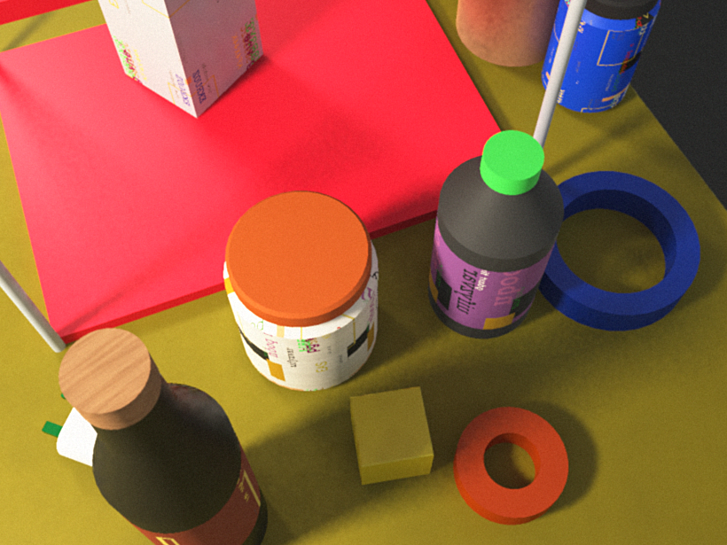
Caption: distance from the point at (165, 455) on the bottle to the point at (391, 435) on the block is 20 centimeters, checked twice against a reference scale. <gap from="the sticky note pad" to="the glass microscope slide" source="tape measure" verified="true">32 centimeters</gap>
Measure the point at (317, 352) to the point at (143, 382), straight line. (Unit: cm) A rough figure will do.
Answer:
It comes to 22 centimeters.
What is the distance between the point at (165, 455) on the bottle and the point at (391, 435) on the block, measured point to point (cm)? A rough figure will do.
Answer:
The stated value is 20 centimeters.
